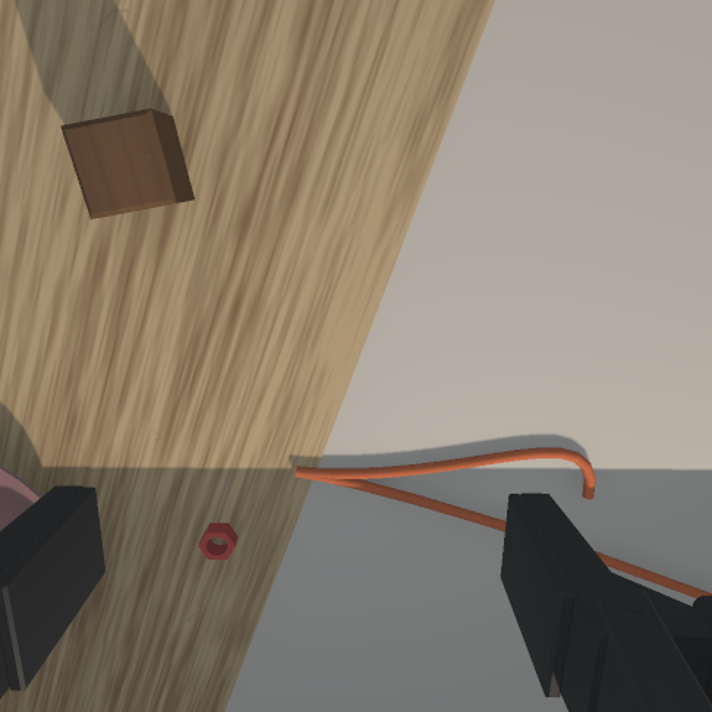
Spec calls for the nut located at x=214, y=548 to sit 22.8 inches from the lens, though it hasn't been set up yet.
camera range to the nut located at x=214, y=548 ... 9.1 inches
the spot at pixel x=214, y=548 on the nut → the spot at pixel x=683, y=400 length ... 7.7 inches
